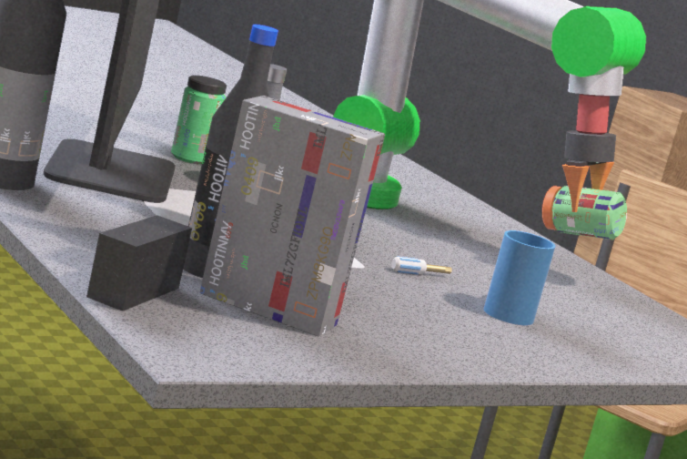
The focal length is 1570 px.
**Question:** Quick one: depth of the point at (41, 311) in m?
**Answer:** 4.3 metres.

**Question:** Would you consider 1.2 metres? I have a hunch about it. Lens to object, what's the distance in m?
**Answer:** 4.3 metres.

